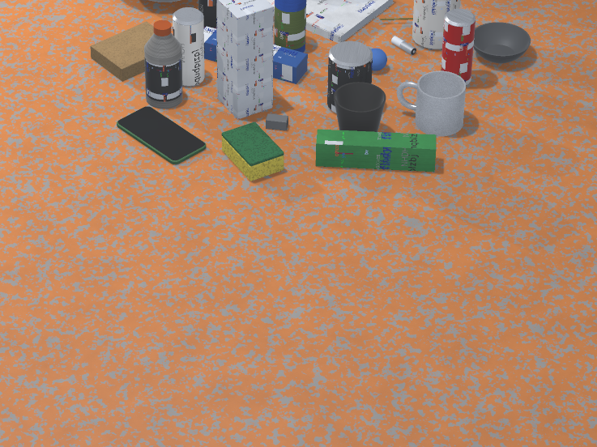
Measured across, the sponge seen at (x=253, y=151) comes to 0.07 meters.
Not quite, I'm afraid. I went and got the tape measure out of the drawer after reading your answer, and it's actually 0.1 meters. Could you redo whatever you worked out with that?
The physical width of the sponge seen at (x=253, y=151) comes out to 0.1 meters.
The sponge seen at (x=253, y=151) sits 4.91 meters from the camera.
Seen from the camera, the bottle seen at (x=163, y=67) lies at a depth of 5.06 meters.
